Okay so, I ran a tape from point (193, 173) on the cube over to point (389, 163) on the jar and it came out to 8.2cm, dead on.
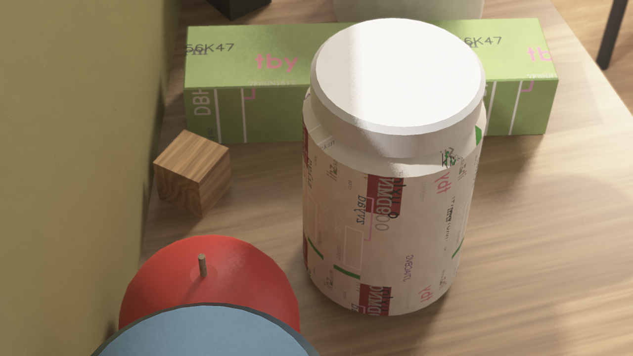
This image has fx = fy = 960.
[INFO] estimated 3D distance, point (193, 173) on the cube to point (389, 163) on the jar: 8.2cm
